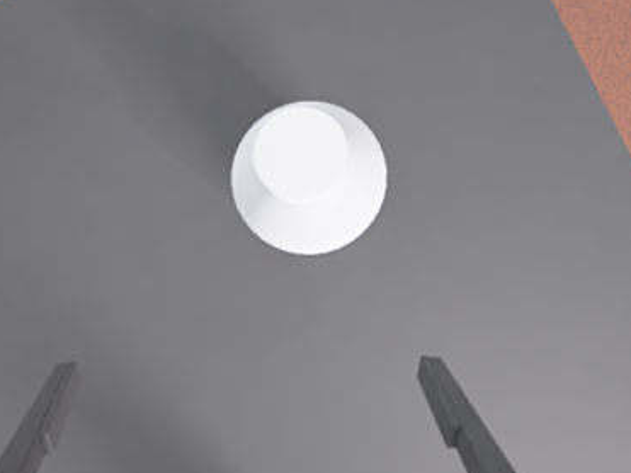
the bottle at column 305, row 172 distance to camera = 15.9 cm
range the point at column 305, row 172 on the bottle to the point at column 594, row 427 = 26.2 cm
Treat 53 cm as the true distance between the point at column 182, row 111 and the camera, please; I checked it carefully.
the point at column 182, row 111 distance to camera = 53 cm
